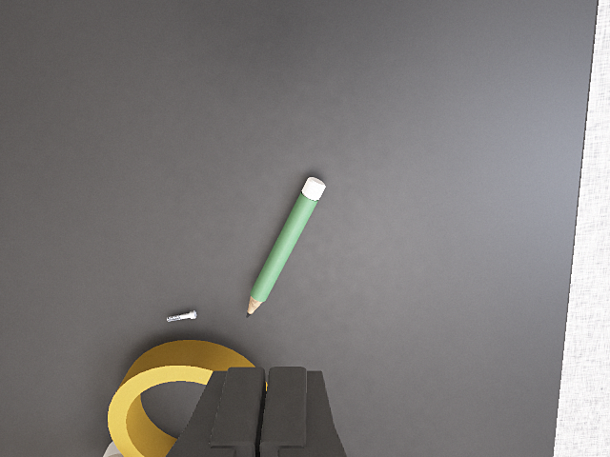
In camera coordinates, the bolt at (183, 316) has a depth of 10 inches.
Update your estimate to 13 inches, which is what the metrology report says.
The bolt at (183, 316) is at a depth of 13 inches.
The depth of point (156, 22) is 10 inches.
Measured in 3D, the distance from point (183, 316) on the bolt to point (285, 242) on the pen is 4 inches.
